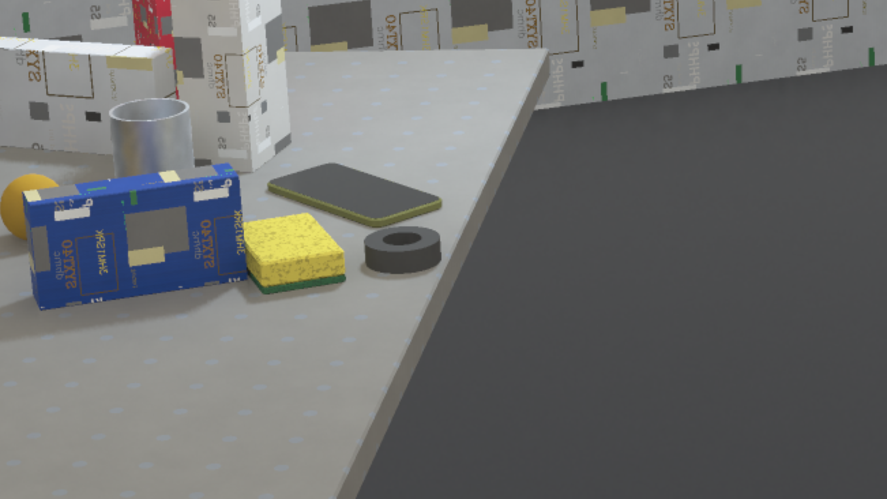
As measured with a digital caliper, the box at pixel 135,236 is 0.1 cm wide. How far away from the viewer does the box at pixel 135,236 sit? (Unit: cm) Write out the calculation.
0.1 cm can't be right, so I'll go by the picture.
Actual size ~ 9.5 cm
Opposite edges: (127, 178), (144, 295)
Apparent size = sqrt((144 - 127)**2 + (295 - 178)**2) = 118 px
Focal length ~ 2900 px
Depth = focal length * actual size / apparent size = 2900 * 9.5 / 118 = 233.5 cm
